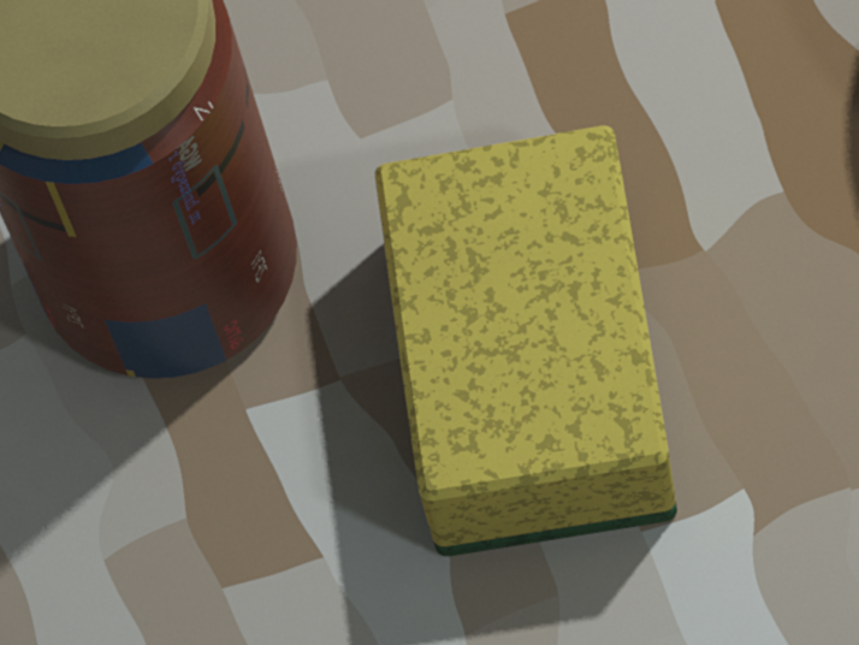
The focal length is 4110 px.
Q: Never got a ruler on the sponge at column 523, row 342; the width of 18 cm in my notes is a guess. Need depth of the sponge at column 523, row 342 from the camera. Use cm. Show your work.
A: Real size ≈ 6.1 cm
Edges: (401, 362), (647, 321)
Size in the image = √((647 - 401)² + (362 - 321)²) = 249 px
Distance from the camera = focal length · real size / size in the image = 4110 · 6.1 / 249 = 100.7 cm
